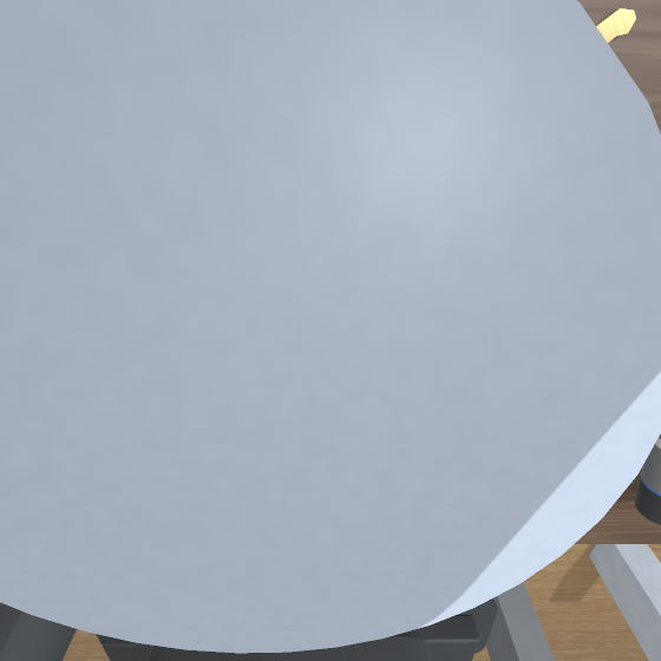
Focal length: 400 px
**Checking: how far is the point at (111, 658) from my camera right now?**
10 centimeters

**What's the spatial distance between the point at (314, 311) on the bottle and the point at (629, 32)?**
16.6 centimeters

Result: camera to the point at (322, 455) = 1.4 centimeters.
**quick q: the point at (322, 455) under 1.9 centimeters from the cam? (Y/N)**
Y

